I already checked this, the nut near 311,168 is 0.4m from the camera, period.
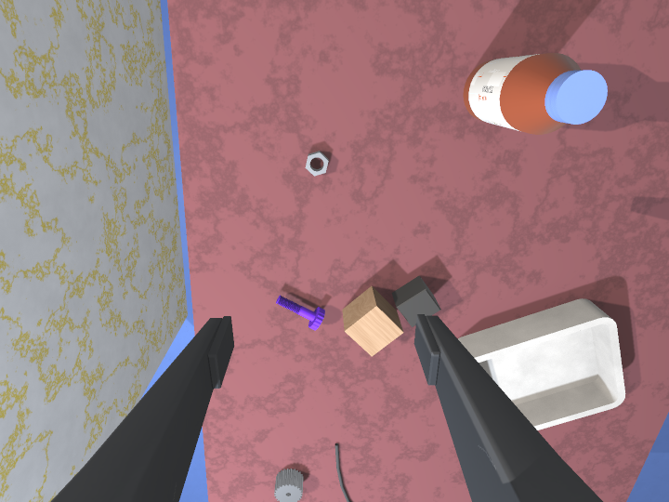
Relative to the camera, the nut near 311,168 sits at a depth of 0.4m.
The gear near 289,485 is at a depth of 0.54m.
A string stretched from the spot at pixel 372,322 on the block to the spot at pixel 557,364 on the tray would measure 0.25m.
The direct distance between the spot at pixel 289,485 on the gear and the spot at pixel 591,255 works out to 0.46m.
